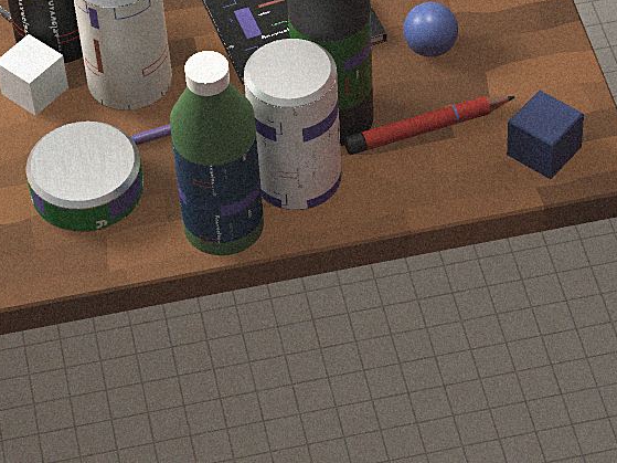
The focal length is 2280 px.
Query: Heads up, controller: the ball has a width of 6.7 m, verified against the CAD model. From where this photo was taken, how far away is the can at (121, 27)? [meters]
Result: 1.69 m
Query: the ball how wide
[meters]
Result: That 6.7 m doesn't fit this picture. I'd estimate 0.04 m.
